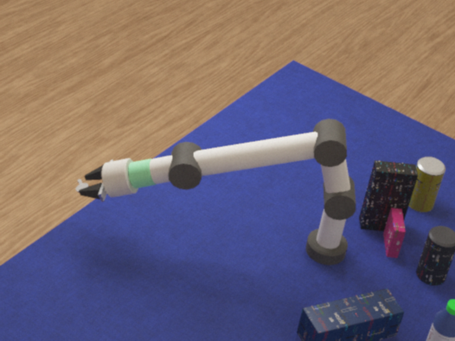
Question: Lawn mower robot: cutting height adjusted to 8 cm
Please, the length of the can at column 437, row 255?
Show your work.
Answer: Distance ~ 224.2 cm
Edge pixels: (428, 284), (447, 227)
Size in pixels = sqrt((447 - 428)**2 + (284 - 227)**2) = 60 px
Focal length ~ 1040 px
Physical size = distance * size in pixels / focal length = 224.2 * 60 / 1040 = 12.9 cm
